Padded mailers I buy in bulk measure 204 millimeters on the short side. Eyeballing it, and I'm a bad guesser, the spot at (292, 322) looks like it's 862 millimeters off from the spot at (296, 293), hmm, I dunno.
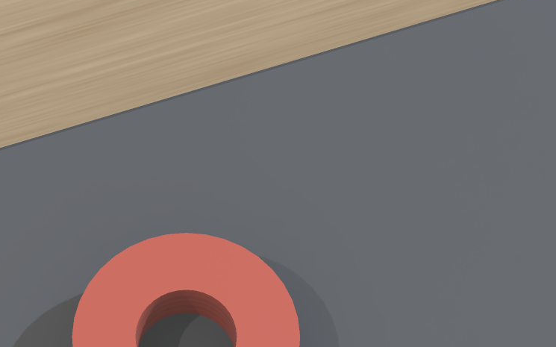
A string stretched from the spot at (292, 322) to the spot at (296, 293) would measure 26 millimeters.
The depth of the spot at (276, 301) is 726 millimeters.
